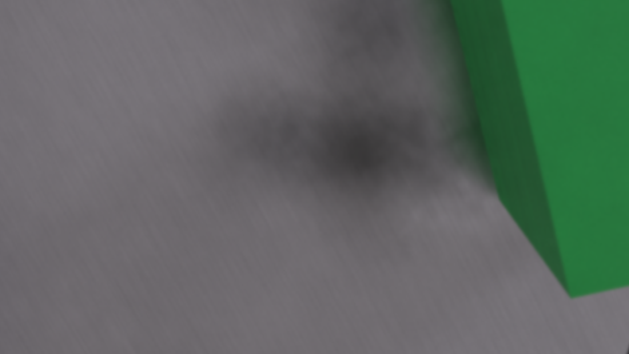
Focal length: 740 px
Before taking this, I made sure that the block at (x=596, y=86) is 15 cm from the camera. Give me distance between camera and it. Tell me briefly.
In camera coordinates, the block at (x=596, y=86) has a depth of 15 cm.
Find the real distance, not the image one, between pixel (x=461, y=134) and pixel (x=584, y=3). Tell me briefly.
The Euclidean distance from pixel (x=461, y=134) to pixel (x=584, y=3) measures 10 cm.
